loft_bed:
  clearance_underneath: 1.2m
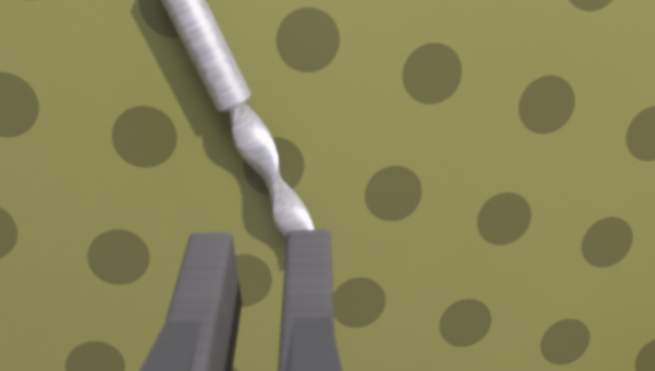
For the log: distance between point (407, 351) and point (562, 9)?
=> around 0.094m
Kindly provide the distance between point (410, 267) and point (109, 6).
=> around 0.095m
